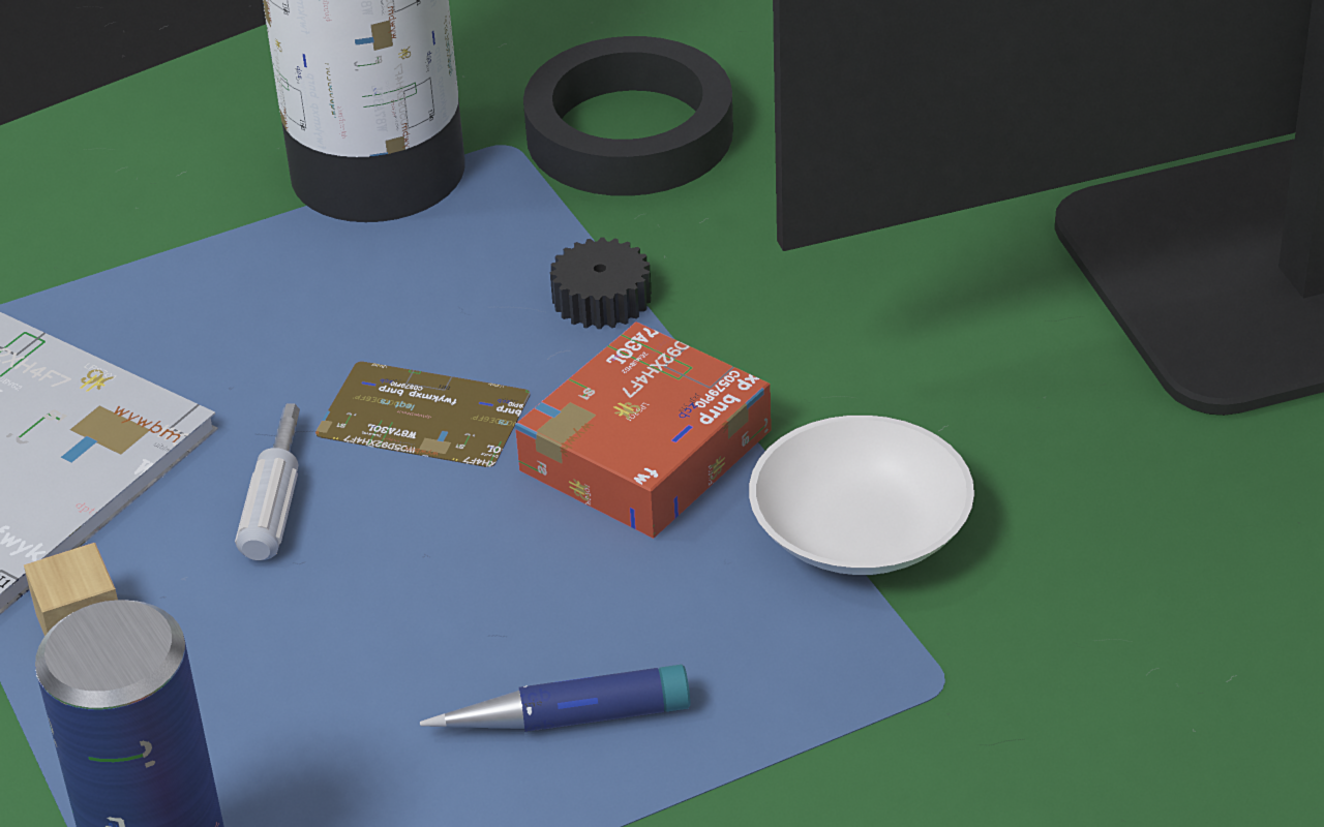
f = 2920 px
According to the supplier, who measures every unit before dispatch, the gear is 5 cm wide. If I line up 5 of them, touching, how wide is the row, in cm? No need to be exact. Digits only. 25
